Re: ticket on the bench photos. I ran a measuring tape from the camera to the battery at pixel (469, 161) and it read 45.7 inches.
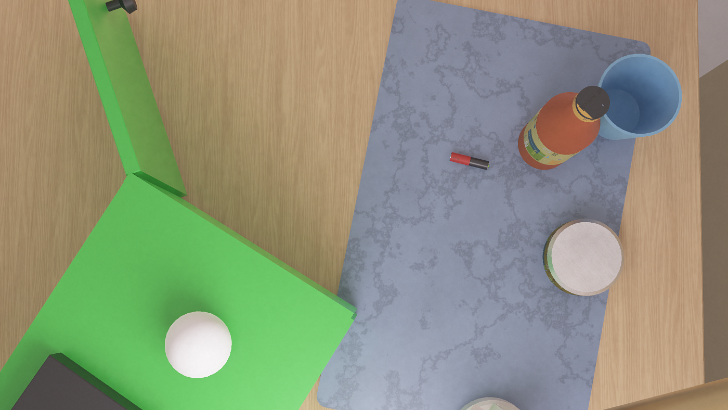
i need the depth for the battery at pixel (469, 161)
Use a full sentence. The camera sees the battery at pixel (469, 161) at a depth of 45.7 inches.
